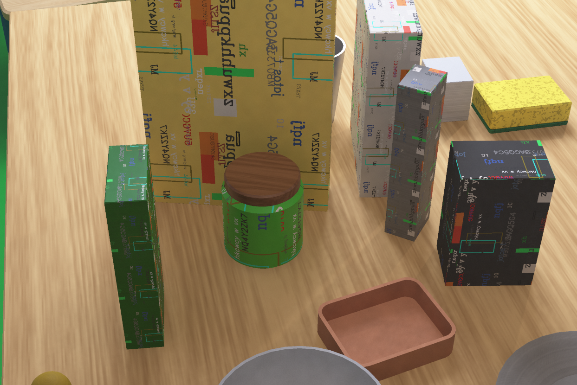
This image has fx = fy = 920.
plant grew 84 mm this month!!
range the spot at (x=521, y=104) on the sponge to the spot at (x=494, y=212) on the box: 332 mm.
